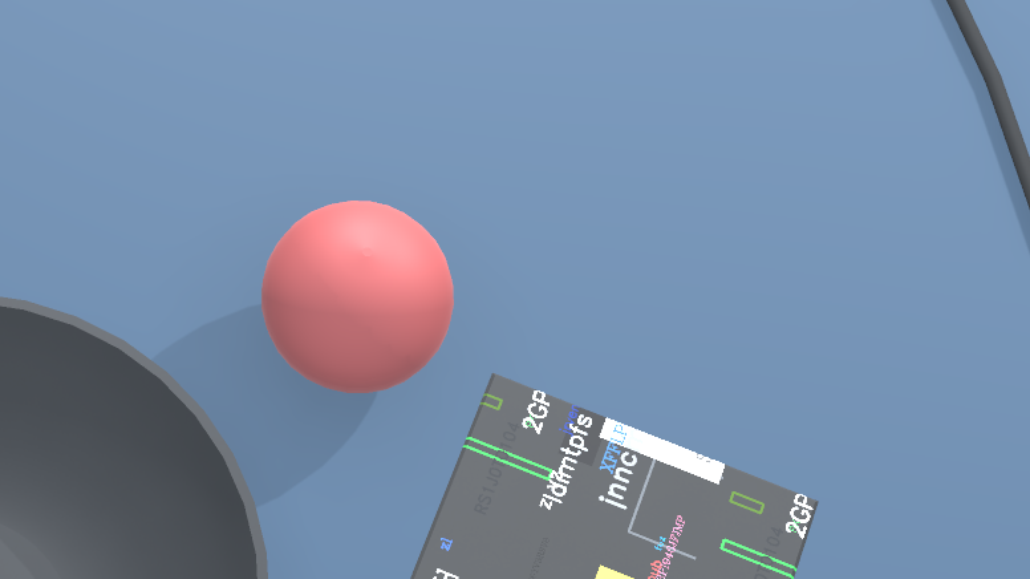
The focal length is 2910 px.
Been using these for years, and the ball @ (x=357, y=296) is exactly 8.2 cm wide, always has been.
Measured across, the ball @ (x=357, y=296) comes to 8.2 cm.
